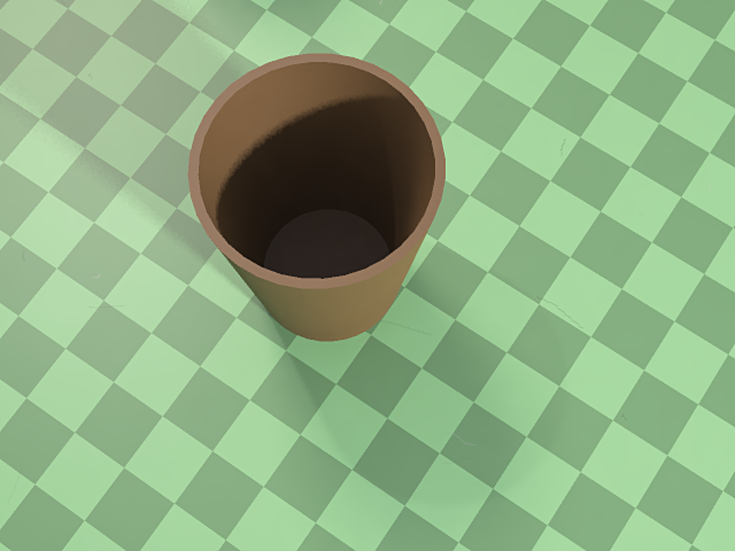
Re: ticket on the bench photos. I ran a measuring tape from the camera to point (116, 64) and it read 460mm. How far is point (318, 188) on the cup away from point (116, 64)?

102mm

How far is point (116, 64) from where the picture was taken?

460mm

